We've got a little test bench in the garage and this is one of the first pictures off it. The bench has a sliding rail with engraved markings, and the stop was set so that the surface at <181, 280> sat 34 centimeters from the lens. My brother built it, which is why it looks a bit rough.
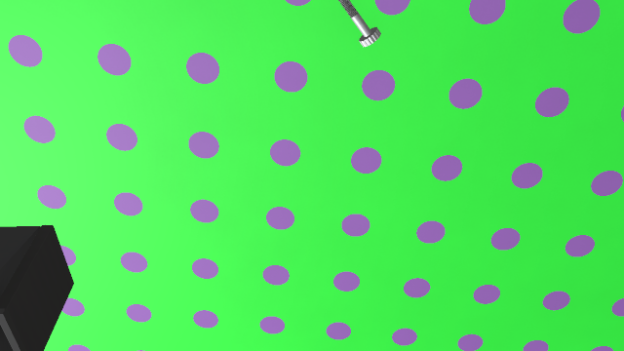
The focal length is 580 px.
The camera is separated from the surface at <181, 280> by 34 centimeters.
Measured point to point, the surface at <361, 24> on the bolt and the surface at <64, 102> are 15 centimeters apart.
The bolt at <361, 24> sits 25 centimeters from the camera.
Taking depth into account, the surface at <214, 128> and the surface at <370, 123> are 8 centimeters apart.
